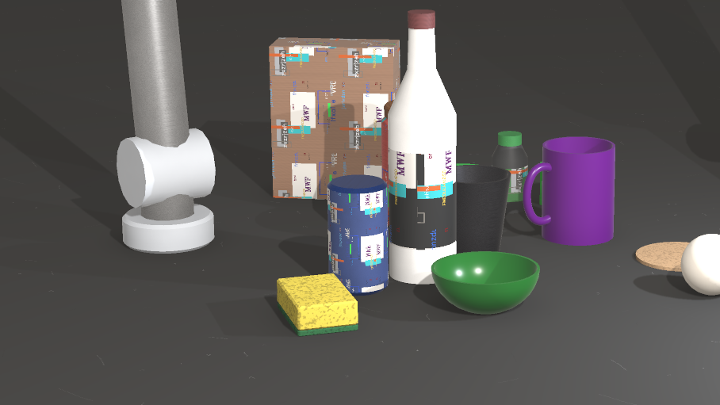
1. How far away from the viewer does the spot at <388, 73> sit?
~7.6 ft
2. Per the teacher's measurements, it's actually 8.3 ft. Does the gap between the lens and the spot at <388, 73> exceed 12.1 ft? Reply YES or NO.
NO
